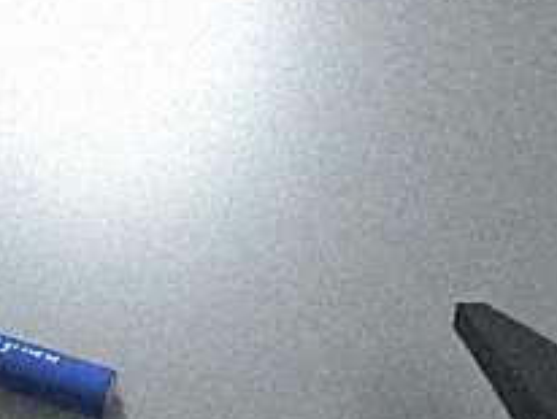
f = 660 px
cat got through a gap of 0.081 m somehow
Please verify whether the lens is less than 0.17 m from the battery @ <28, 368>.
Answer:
Yes
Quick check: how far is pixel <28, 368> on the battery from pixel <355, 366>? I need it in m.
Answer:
Approx. 0.073 m
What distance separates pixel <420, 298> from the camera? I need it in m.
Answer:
Approx. 0.172 m
